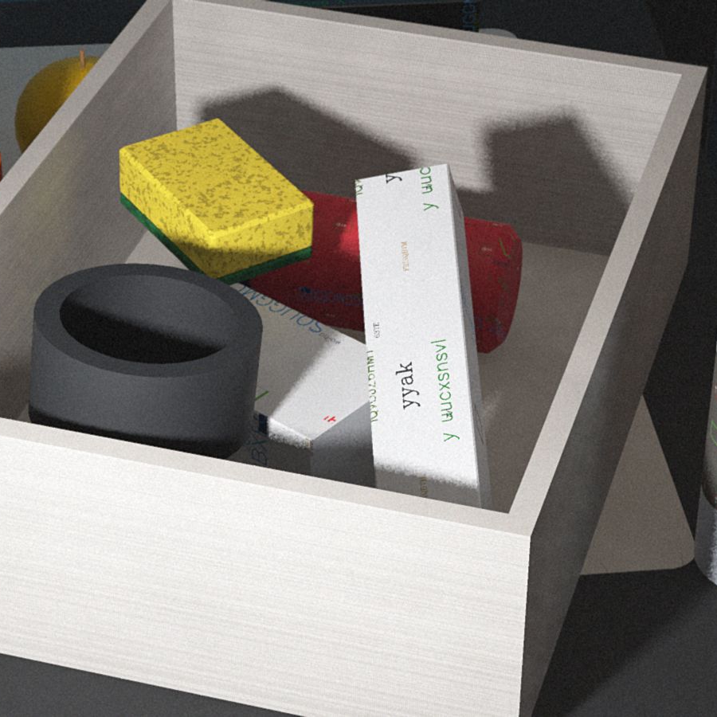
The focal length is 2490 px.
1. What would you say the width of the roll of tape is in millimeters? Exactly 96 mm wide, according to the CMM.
96 mm
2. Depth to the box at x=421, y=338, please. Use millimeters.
about 1092 mm
